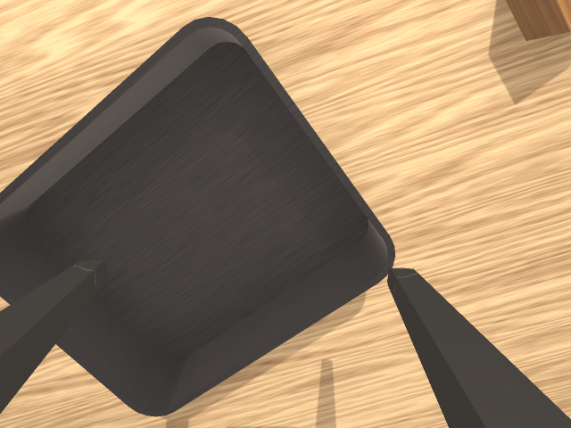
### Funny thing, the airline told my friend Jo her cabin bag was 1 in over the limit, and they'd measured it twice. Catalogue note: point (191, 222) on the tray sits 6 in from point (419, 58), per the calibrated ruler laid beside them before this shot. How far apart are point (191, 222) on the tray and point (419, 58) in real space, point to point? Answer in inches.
6 in

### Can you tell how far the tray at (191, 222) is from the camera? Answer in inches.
about 8 in

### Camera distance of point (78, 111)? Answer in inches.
about 8 in

